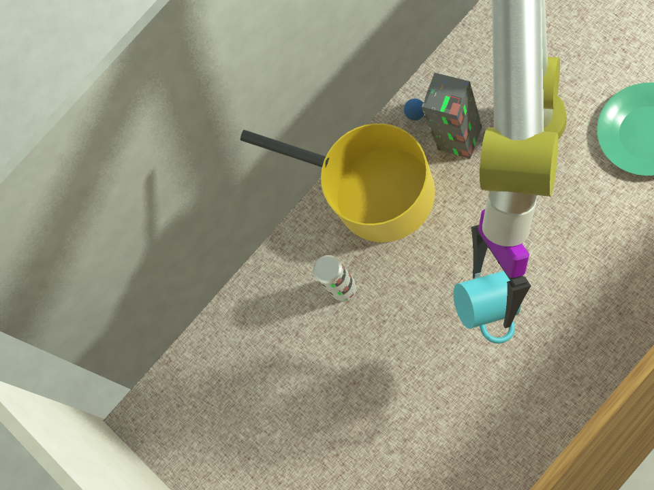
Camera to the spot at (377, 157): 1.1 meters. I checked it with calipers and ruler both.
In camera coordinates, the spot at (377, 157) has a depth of 1.1 meters.
